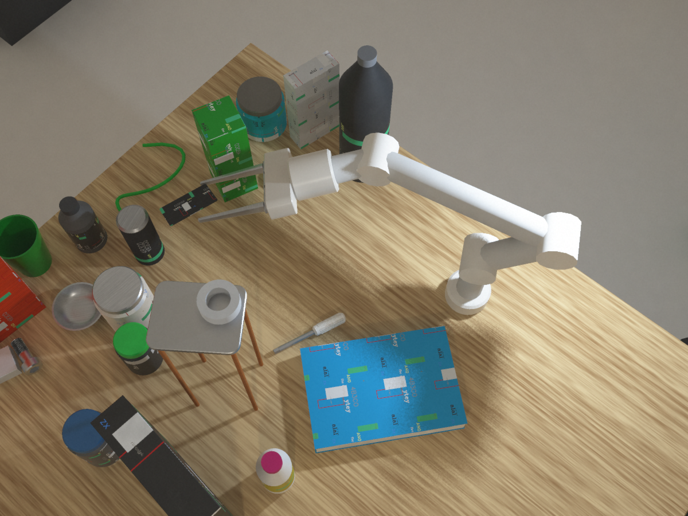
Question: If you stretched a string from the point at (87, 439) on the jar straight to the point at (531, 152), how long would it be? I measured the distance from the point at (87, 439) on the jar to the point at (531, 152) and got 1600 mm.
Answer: 1600 mm

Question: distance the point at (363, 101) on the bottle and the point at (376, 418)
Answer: 461 mm

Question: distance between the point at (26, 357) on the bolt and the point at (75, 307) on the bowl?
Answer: 106 mm

